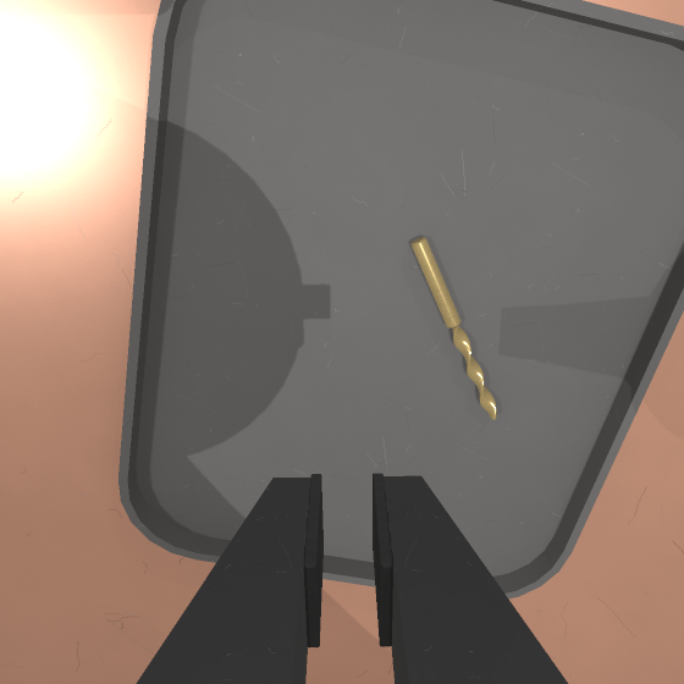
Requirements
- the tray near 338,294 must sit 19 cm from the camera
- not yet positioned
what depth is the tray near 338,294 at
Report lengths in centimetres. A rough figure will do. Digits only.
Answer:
21
